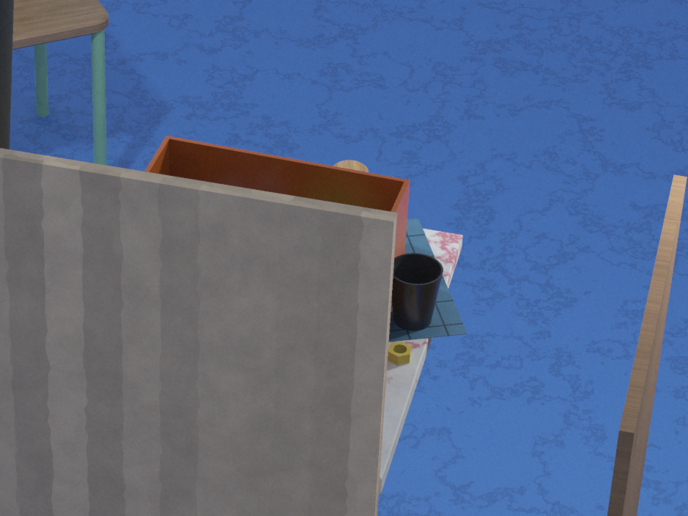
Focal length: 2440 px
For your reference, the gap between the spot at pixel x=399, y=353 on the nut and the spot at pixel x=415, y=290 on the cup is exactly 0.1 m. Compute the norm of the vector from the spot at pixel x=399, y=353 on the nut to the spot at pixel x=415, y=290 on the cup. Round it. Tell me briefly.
Using the given value, 0.1 m.
